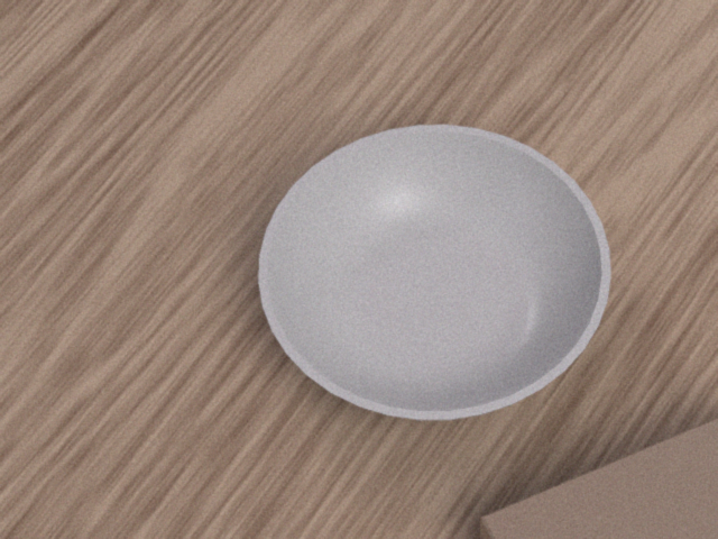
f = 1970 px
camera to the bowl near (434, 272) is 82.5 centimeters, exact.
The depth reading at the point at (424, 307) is 81.6 centimeters.
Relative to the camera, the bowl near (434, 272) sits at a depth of 82.5 centimeters.
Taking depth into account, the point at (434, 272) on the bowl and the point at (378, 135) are 6.2 centimeters apart.
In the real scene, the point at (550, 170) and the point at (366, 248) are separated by 8.4 centimeters, point to point.
